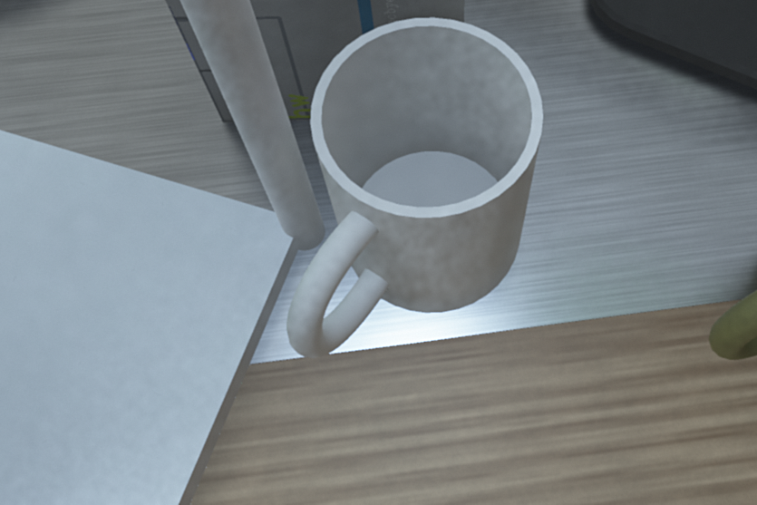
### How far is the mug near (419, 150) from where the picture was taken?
0.317 m.

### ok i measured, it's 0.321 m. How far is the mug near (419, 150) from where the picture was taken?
0.321 m.

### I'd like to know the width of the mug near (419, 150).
0.061 m.

